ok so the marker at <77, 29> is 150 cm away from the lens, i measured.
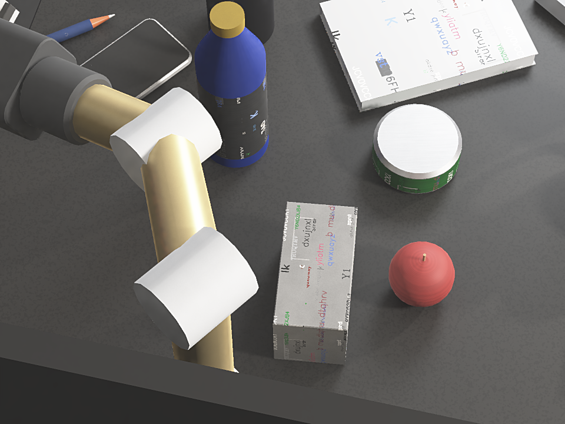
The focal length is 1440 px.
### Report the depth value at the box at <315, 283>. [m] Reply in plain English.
1.28 meters from the camera.

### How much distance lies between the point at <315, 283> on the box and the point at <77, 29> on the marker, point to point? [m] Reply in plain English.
It comes to 0.42 meters.

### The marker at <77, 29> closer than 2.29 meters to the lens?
Yes

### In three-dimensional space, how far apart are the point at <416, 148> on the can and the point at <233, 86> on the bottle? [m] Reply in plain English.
I get 0.2 meters.

